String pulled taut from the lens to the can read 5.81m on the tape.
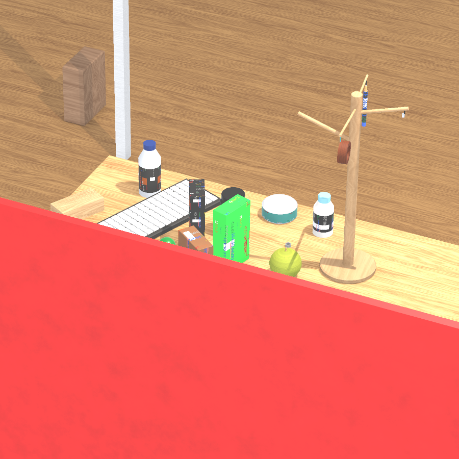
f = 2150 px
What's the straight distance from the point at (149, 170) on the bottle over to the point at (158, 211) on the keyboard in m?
Around 0.12m
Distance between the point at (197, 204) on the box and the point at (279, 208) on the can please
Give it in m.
Around 0.29m
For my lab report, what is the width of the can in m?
Around 0.1m
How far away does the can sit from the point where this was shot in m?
5.81m
